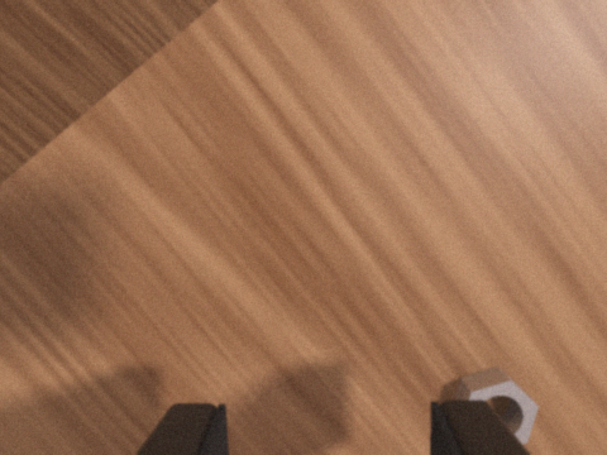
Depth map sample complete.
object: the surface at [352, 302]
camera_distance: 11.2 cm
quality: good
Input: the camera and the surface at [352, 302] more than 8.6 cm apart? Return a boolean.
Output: True
